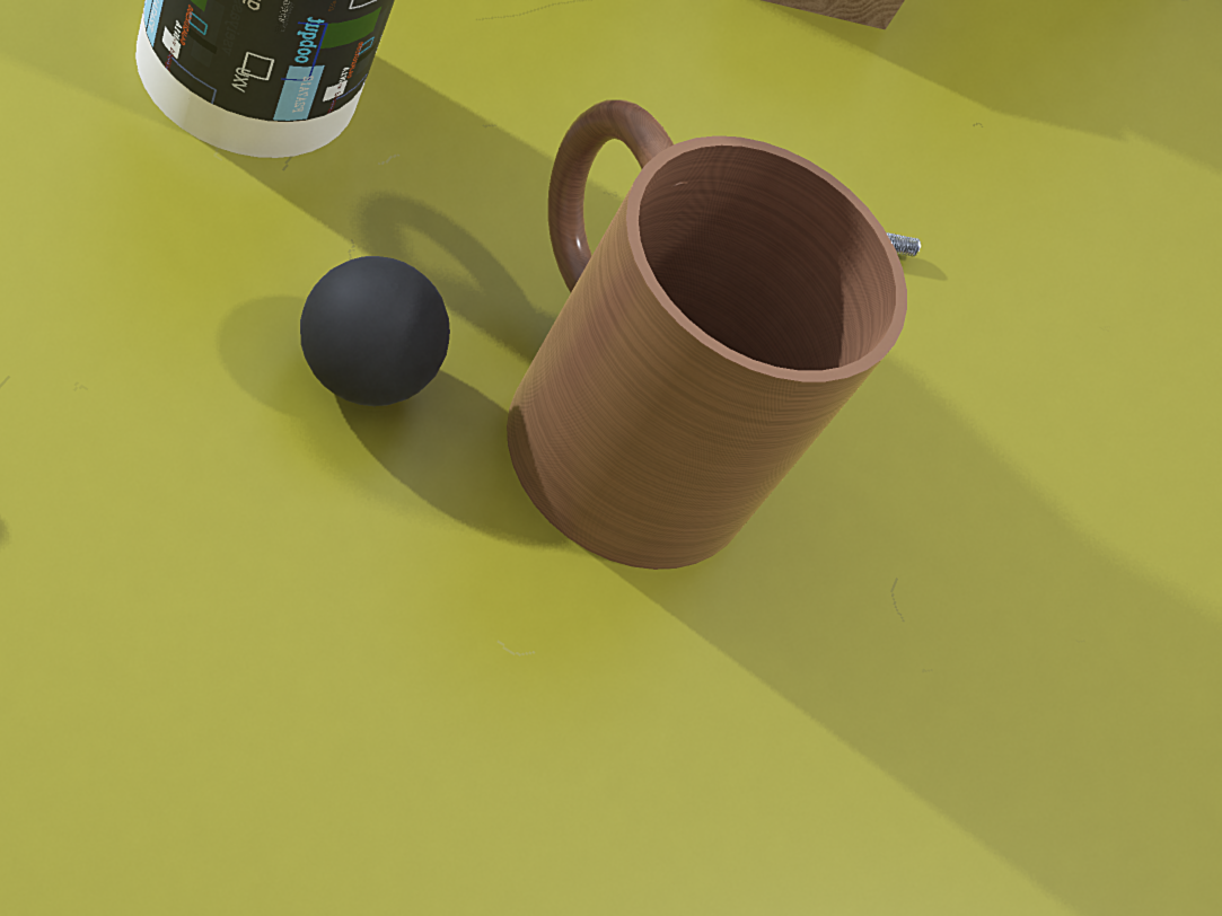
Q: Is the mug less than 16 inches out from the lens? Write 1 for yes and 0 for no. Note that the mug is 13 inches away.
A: 1
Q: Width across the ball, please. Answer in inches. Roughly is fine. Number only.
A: 1
